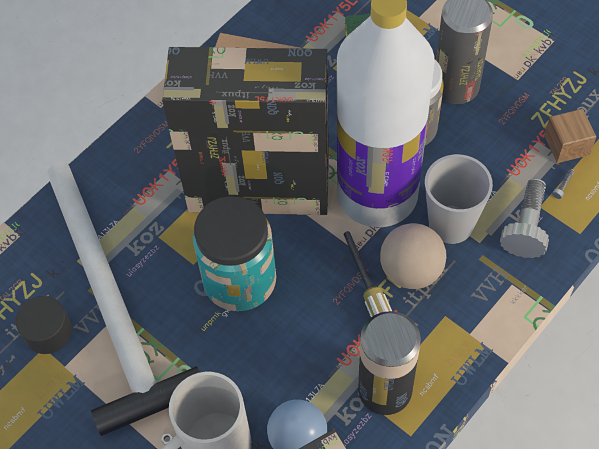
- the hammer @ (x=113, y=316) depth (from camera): 1.12 meters
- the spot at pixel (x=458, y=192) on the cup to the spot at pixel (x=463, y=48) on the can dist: 0.15 meters
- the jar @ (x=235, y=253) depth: 1.05 meters
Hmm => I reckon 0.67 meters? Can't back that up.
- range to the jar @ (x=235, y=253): 1.05 meters
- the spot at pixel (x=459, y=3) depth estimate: 1.16 meters
